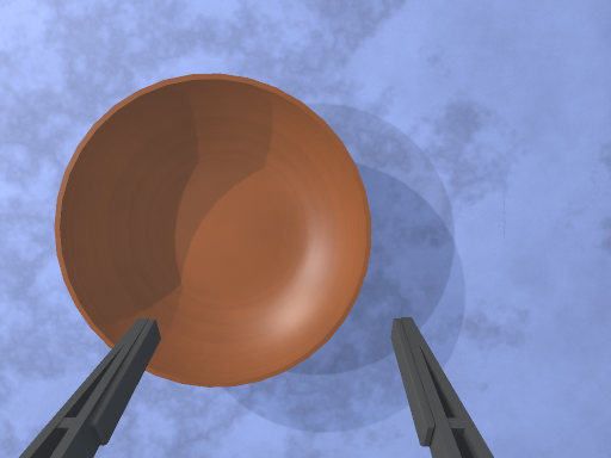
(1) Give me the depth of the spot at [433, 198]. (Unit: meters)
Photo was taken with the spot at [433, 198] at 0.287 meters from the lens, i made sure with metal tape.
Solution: 0.287 meters
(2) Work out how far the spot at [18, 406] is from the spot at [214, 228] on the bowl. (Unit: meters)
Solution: 0.225 meters
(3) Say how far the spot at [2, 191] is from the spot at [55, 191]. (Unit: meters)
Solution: 0.041 meters
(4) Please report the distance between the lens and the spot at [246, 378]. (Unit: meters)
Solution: 0.248 meters
